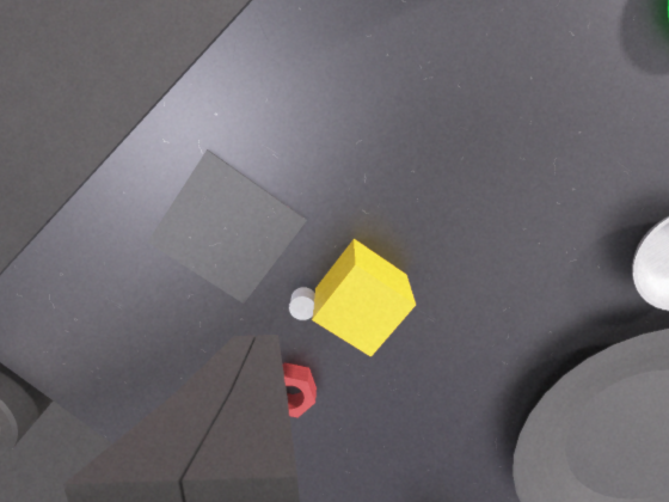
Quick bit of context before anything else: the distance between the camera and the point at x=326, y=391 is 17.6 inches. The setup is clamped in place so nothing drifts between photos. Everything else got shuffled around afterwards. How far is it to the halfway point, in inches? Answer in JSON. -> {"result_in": 8.8}
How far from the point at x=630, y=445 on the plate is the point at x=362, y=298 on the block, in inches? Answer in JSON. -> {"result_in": 12.7}
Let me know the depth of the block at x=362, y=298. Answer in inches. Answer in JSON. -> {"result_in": 13.9}
